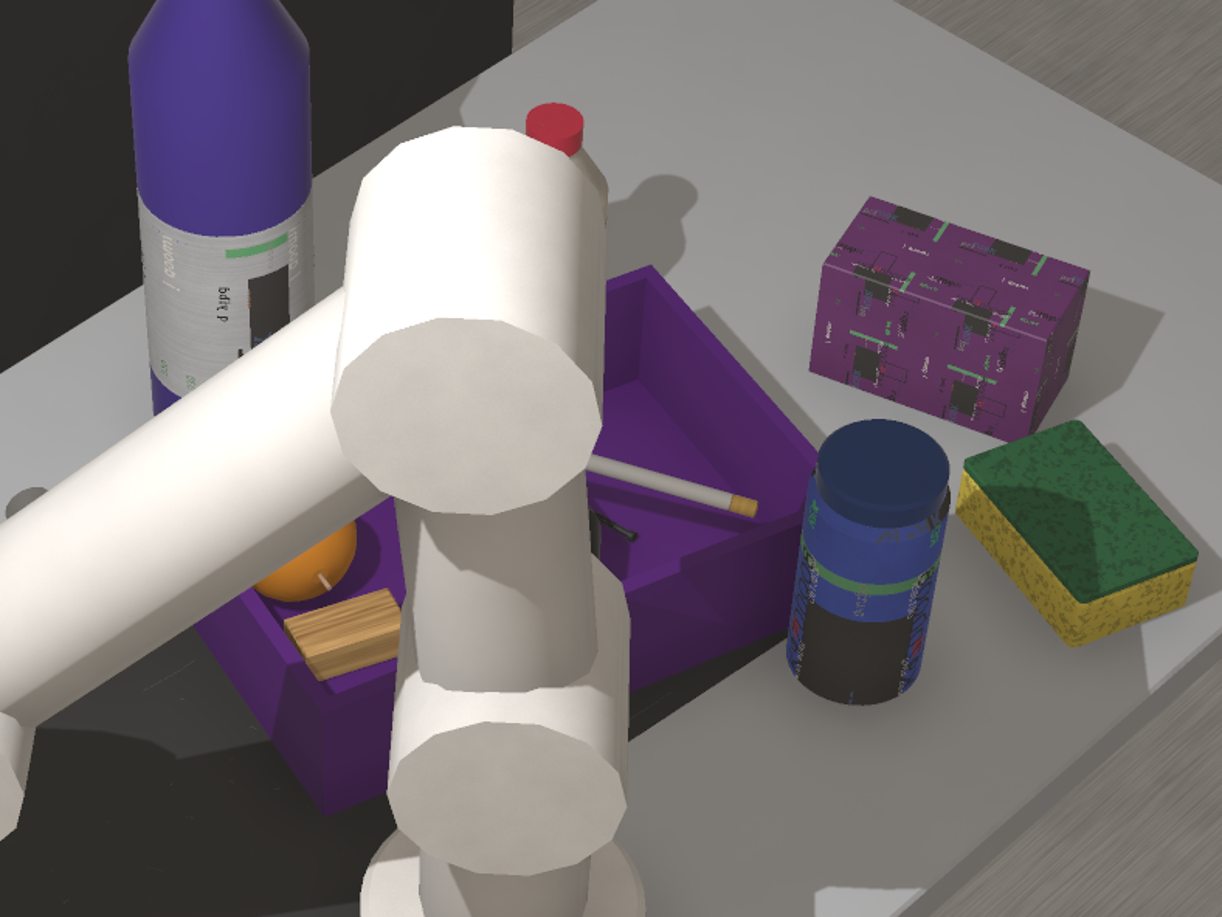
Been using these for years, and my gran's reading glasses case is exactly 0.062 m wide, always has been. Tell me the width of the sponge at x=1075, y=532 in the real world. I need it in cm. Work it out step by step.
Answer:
Distance from the camera ≈ 170.7 cm
Opposite edges: (1015, 582), (1134, 482)
Size in the image = sqrt((1134 - 1015)^2 + (582 - 482)^2) = 155 px
Focal length ≈ 3330 px
Actual size = distance from the camera * size in the image / focal length = 170.7 * 155 / 3330 = 7.9 cm
